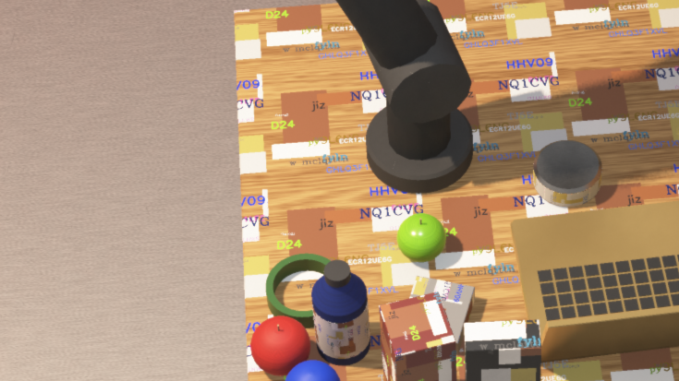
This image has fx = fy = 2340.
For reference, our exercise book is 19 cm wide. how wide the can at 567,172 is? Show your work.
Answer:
Distance ~ 288.3 cm
Edges: (533, 173), (601, 173)
Span in pixels = 601 - 533 = 68 px
Actual span = distance * span in pixels / focal length = 288.3 * 68 / 2340 = 8.4 cm
